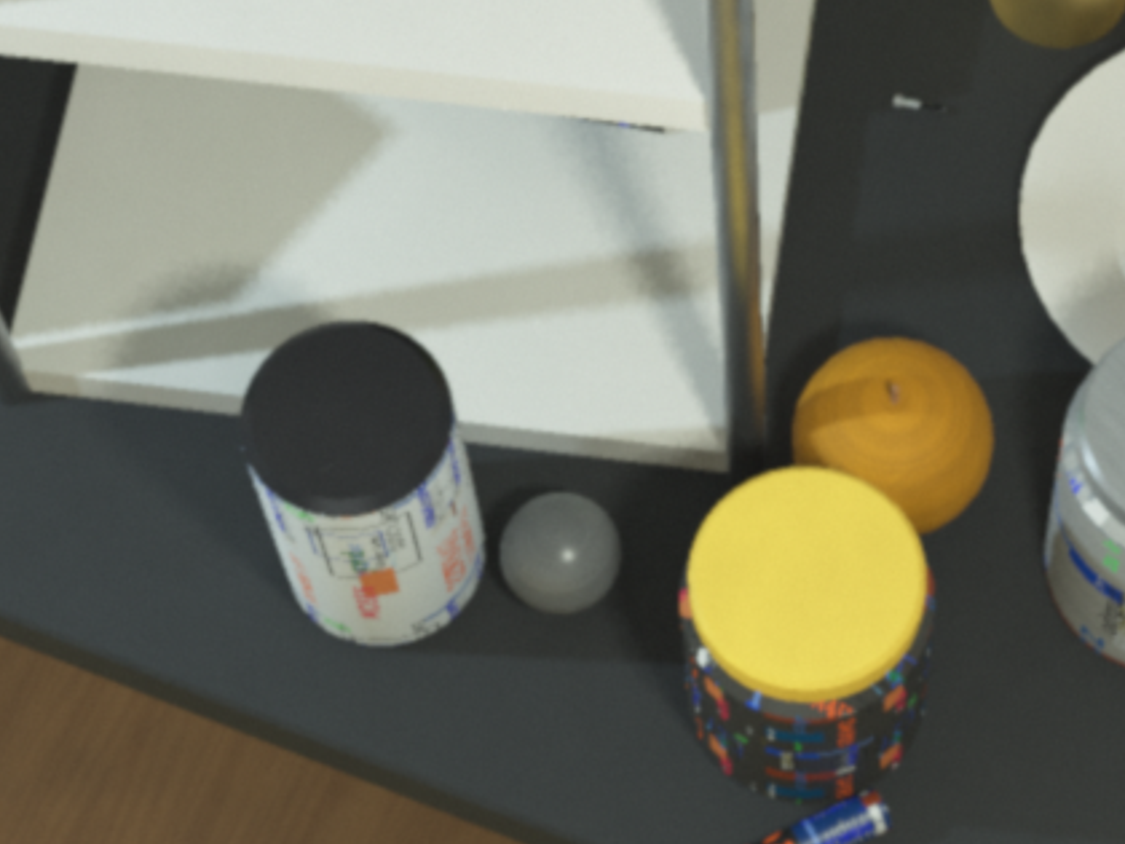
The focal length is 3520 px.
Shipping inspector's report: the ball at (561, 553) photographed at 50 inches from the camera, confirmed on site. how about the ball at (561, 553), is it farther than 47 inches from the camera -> Yep
